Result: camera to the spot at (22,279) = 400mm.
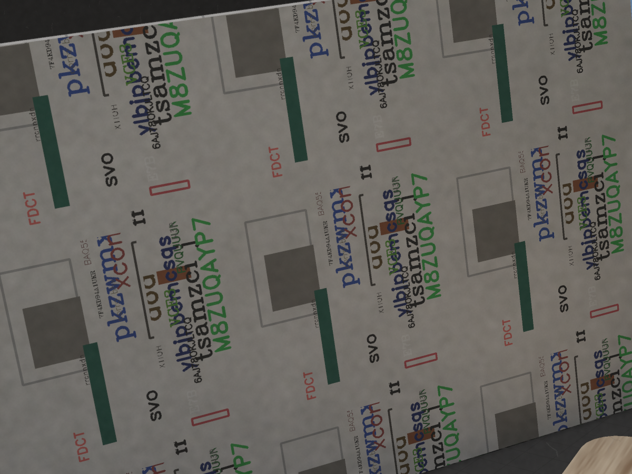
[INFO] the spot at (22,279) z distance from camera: 400mm
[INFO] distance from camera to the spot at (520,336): 486mm
